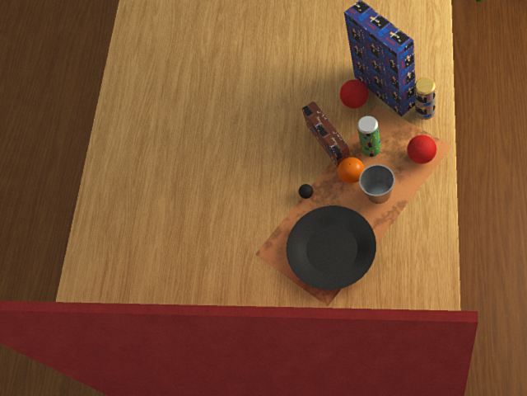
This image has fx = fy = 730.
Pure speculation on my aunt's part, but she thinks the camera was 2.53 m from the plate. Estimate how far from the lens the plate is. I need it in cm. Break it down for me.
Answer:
True size ~ 22.9 cm
Edge pixels: (291, 267), (370, 228)
Size in pixels = sqrt((370 - 291)**2 + (267 - 228)**2) = 88 px
Depth = focal length * true size / size in pixels = 730 * 22.9 / 88 = 190.0 cm
